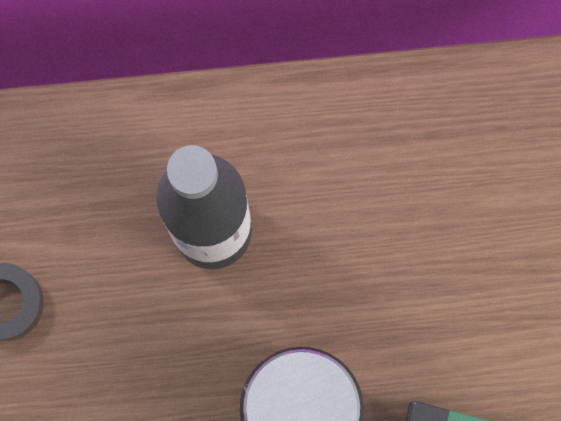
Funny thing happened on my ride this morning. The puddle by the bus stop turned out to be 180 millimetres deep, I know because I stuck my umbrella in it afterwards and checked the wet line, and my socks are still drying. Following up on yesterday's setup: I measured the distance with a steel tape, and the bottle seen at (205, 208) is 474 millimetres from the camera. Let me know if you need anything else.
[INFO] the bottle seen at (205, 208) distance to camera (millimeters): 474
